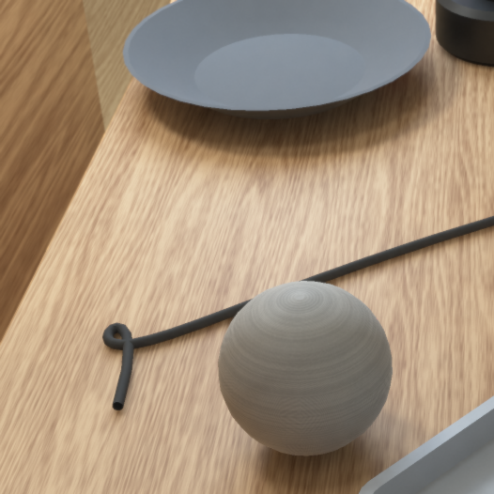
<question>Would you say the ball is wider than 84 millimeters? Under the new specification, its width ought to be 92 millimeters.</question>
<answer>nope</answer>
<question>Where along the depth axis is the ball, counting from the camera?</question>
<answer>481 millimeters</answer>
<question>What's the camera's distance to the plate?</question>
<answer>812 millimeters</answer>
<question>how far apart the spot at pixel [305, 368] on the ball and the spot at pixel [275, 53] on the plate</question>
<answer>373 millimeters</answer>
